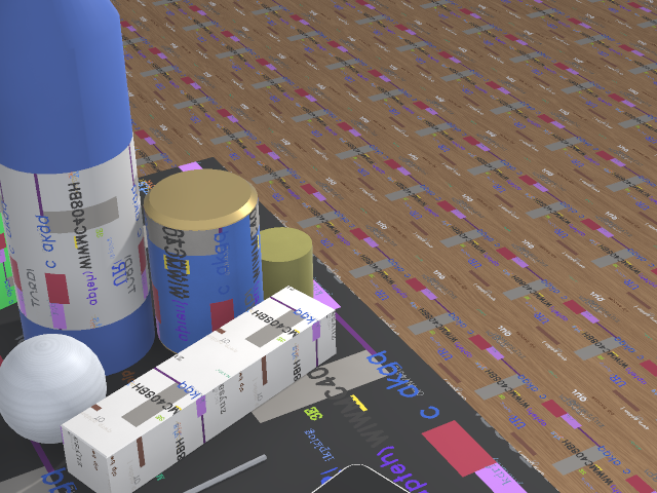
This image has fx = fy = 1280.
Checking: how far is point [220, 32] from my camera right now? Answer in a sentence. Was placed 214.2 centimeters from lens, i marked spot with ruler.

The answer is 214.2 centimeters.

